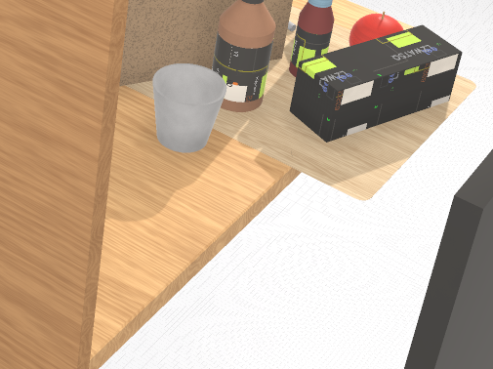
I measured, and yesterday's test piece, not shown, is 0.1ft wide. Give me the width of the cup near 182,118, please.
roughly 0.2ft

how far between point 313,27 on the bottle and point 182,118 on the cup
roughly 0.8ft

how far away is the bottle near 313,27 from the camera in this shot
roughly 5.2ft

